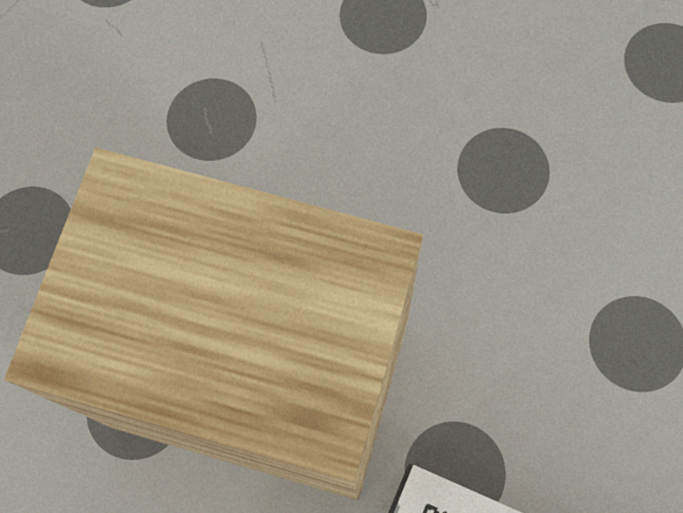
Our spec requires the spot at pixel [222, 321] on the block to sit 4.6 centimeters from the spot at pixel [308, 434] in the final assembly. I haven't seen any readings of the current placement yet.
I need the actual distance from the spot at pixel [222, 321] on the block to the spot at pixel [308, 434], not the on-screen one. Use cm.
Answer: About 2.4 cm.
